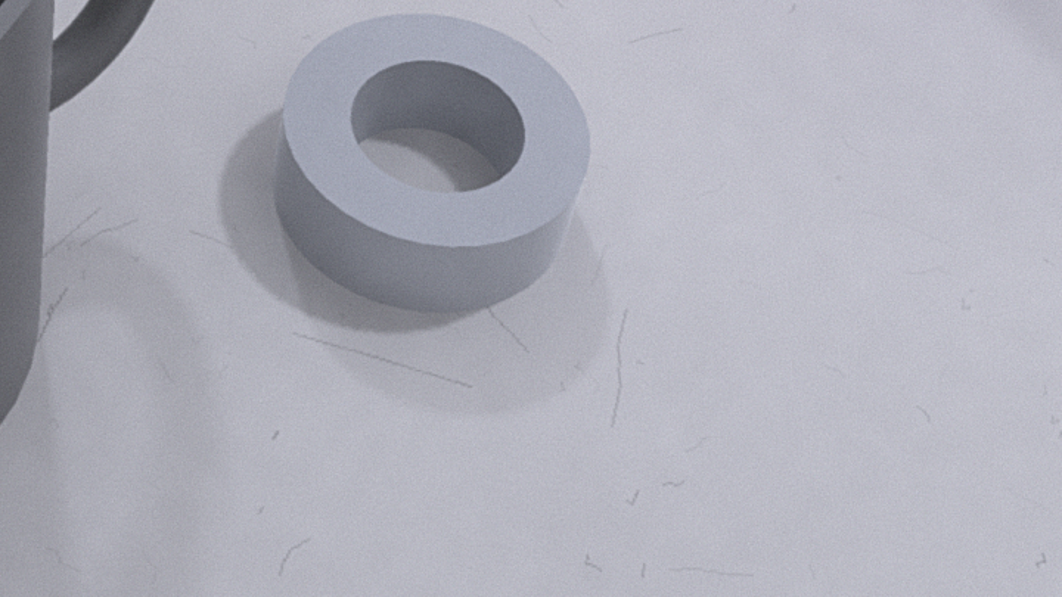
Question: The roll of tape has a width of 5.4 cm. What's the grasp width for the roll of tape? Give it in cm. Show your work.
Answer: Real size = 5.4 cm, as given
So the width is 5.4 cm.
